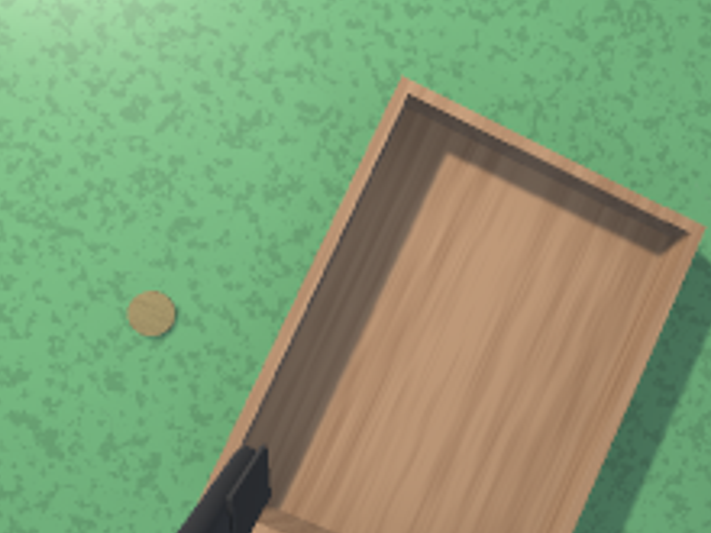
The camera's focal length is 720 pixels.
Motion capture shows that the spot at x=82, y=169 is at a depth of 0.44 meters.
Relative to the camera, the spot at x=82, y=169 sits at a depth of 0.44 meters.
